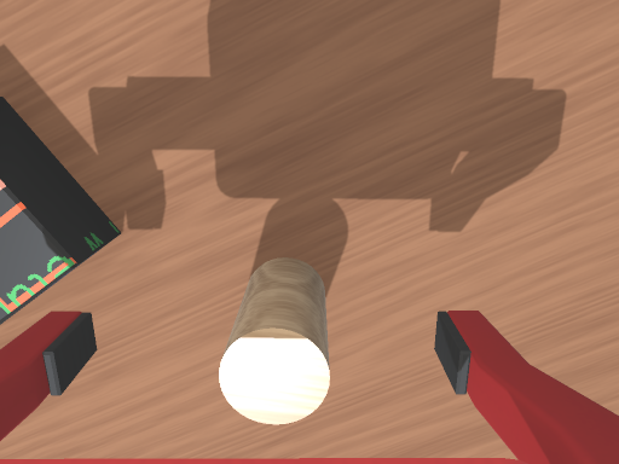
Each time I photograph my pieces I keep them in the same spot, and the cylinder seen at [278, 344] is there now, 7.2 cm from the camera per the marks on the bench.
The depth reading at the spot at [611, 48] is 8.9 cm.
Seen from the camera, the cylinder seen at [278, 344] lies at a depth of 7.2 cm.
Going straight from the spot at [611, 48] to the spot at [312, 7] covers 5.8 cm.
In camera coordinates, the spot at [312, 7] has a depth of 8.7 cm.
